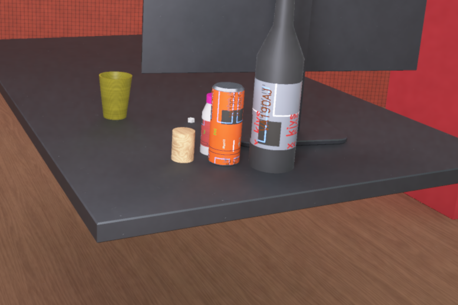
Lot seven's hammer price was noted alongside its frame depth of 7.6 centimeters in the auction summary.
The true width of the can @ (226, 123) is 5.2 centimeters.
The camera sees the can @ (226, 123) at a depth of 104.4 centimeters.
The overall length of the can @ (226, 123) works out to 14 centimeters.
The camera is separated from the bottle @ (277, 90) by 101.3 centimeters.
